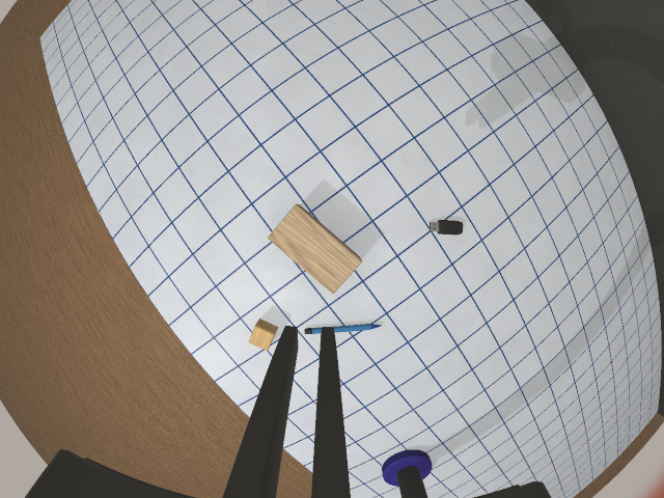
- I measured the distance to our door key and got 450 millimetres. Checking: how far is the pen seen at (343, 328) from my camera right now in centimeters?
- 37.7 cm
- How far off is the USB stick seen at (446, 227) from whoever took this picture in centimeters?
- 35.9 cm
